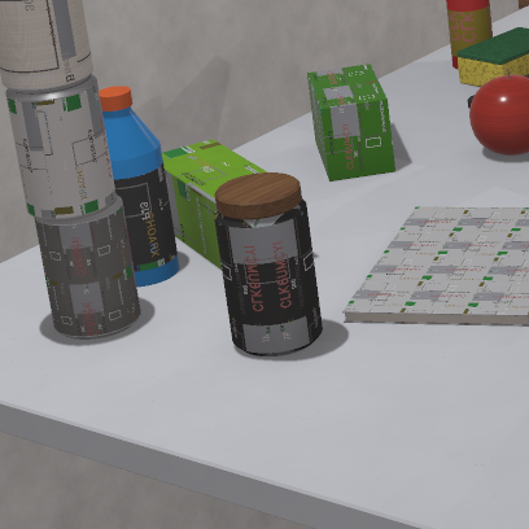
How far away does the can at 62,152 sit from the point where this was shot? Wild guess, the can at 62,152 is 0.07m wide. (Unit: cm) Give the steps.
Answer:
Physical size ≈ 7.3 cm
Edge pixels: (16, 158), (106, 143)
Apparent size = sqrt((106 - 16)^2 + (158 - 143)^2) = 91 px
Focal length ≈ 2070 px
Depth = focal length * physical size / apparent size = 2070 * 7.3 / 91 = 166.1 cm
